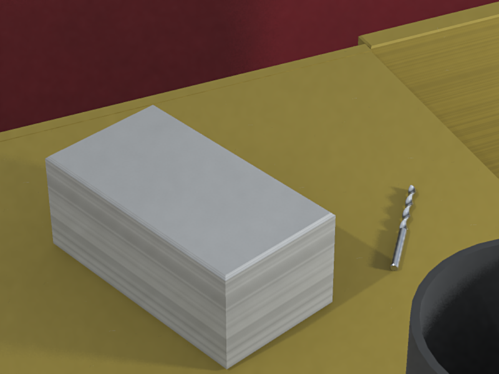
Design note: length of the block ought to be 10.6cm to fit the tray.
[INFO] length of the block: 12.5cm
